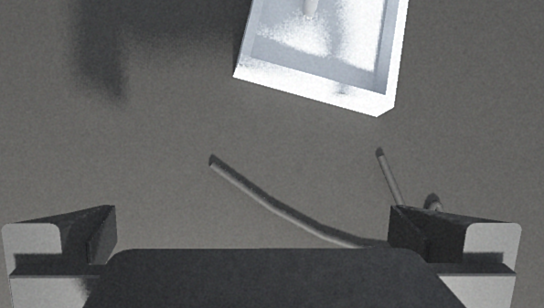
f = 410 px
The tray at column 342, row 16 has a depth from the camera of 0.255 m.
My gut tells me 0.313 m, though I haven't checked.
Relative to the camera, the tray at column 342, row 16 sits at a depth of 0.255 m.
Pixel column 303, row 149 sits 0.235 m from the camera.
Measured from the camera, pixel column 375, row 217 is 0.238 m away.
